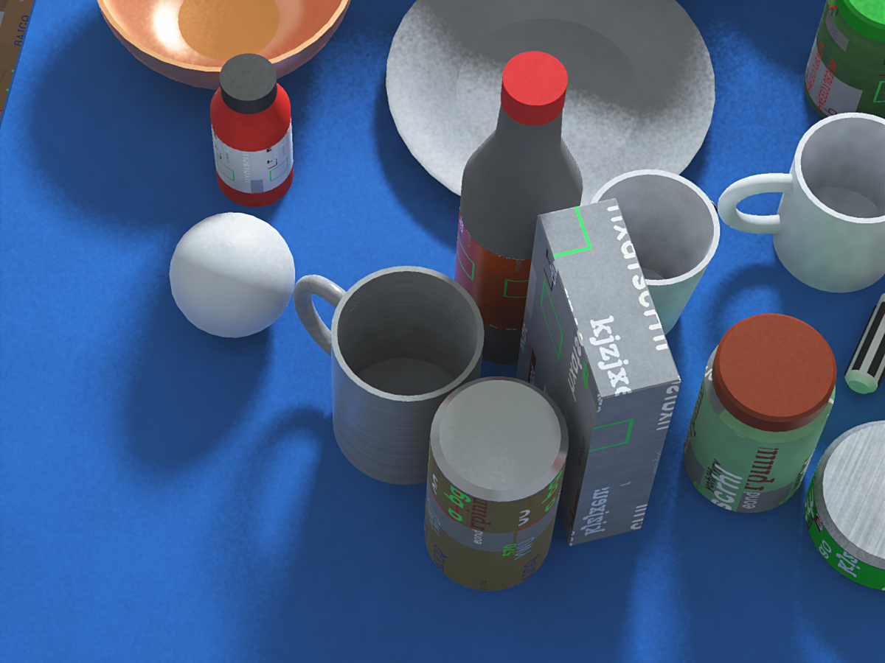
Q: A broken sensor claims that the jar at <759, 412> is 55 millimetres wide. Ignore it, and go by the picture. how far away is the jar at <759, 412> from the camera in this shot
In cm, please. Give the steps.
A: Physical span ≈ 6.3 cm
Opposite edges: (698, 394), (821, 431)
Span in pixels = √((821 - 698)² + (431 - 394)²) = 128 px
Focal length ≈ 2340 px
Distance from the camera = focal length · physical span / span in pixels = 2340 · 6.3 / 128 = 115.2 cm
